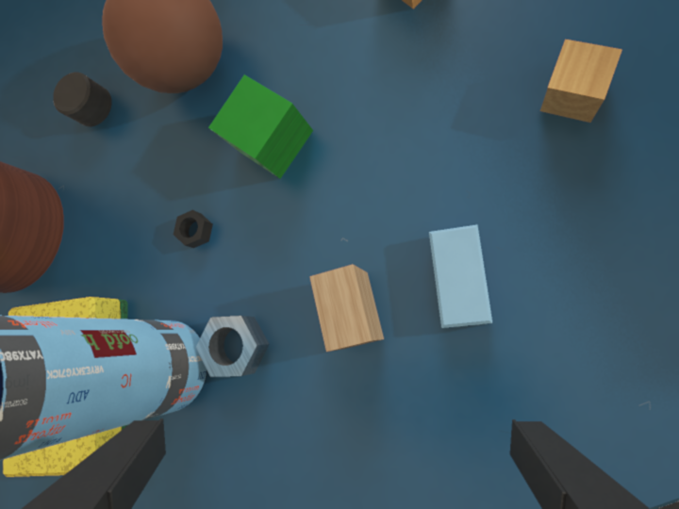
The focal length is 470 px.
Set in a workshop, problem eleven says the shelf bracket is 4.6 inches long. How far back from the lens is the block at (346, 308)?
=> 8.8 inches.
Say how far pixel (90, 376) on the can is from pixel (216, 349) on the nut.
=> 3.3 inches.
